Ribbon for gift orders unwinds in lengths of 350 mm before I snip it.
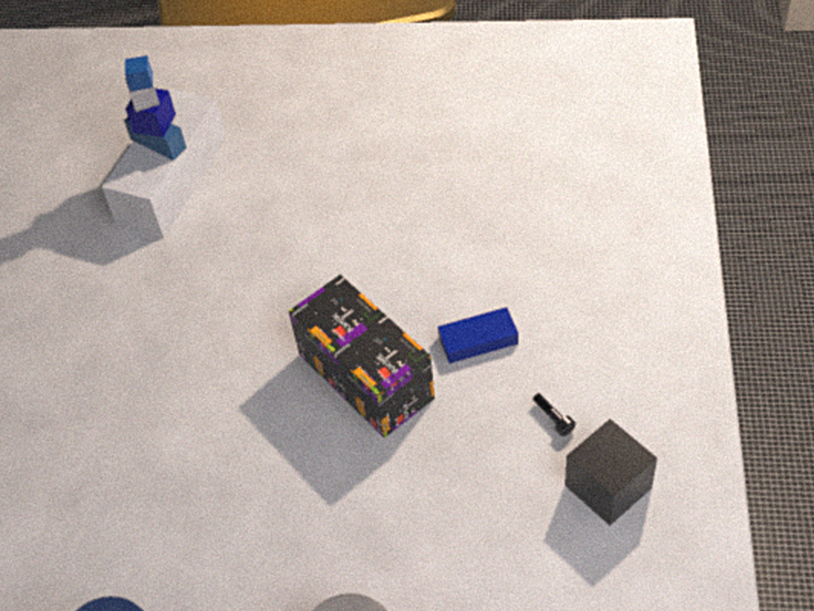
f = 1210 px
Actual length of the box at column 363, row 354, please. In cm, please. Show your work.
Distance from the camera ≈ 114.0 cm
Edge pixels: (306, 297), (419, 409)
Size in the image = √((419 - 306)² + (409 - 297)²) = 159 px
True size = distance from the camera · size in the image / focal length = 114.0 · 159 / 1210 = 15.0 cm
